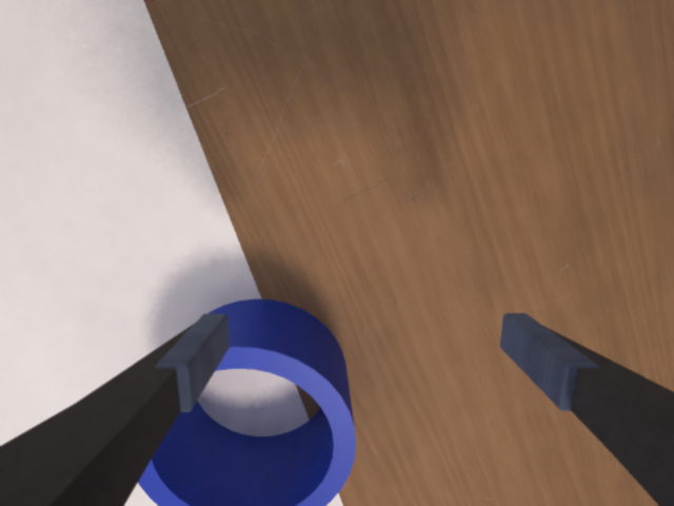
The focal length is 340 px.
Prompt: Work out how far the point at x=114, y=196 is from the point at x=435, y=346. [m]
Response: 0.18 meters

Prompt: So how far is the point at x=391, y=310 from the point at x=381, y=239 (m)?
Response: 0.039 meters

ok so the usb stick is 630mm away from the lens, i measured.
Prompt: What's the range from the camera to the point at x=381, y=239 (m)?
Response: 0.174 meters

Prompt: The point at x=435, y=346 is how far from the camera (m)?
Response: 0.191 meters

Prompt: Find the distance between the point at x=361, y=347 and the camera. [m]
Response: 0.189 meters

